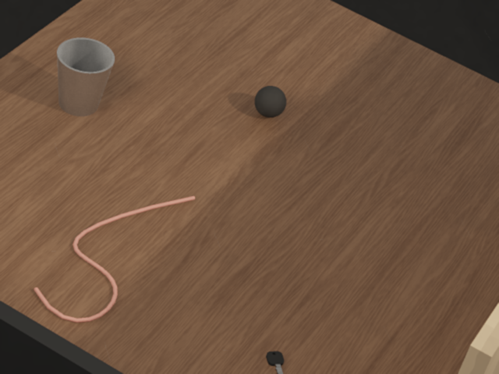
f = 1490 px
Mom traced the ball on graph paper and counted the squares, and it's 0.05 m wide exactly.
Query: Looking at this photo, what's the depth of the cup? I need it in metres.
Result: 2.26 m
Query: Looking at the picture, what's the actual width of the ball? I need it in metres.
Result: 0.05 m
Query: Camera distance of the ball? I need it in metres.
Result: 2.38 m
